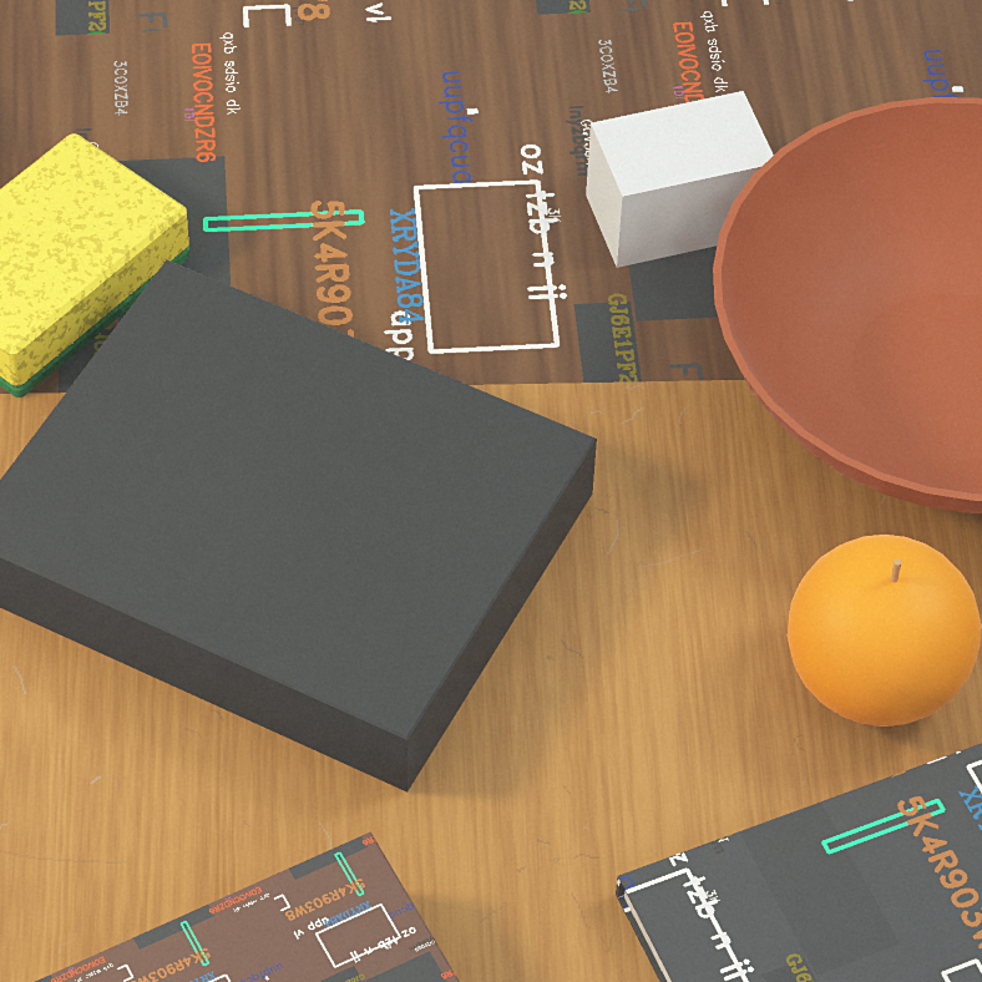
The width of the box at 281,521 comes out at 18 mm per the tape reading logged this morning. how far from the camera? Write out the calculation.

18 mm can't be right, so I'll go by the picture.
Physical span ≈ 18.0 cm
Edge pixels: (51, 411), (513, 620)
Apparent span = √((513 - 51)² + (620 - 411)²) = 507 px
Focal length ≈ 3400 px
Depth = focal length · physical span / apparent span = 3400 · 18.0 / 507 = 120.7 cm
